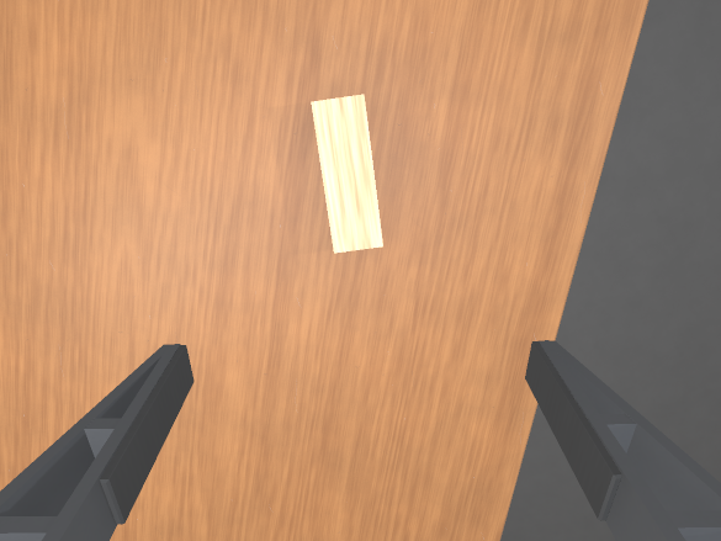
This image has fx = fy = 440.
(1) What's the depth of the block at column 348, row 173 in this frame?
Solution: About 29.6 centimetres from the camera.
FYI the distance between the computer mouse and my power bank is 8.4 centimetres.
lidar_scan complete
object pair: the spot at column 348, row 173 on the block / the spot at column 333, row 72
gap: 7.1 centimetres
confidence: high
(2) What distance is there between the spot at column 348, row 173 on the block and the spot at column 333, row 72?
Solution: 7.1 centimetres
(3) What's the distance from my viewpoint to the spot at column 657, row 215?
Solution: That's 102.2 centimetres.
